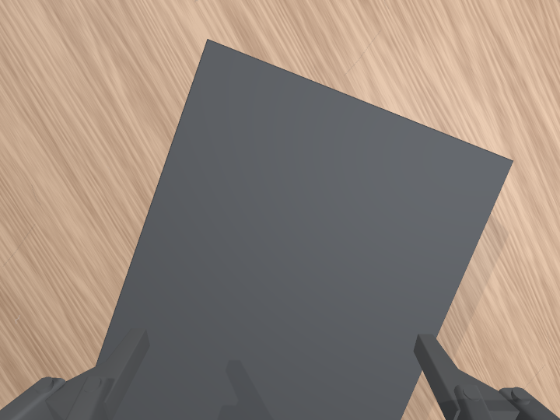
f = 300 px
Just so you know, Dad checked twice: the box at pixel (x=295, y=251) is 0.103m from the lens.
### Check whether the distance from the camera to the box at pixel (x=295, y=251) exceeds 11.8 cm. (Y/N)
N

